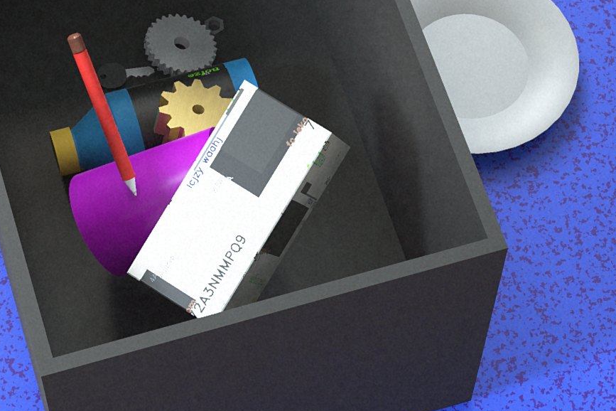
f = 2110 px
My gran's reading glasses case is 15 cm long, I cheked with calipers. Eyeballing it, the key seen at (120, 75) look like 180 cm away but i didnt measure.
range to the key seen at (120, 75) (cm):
143
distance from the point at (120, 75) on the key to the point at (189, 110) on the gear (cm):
12
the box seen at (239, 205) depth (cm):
120
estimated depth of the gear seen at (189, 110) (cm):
133
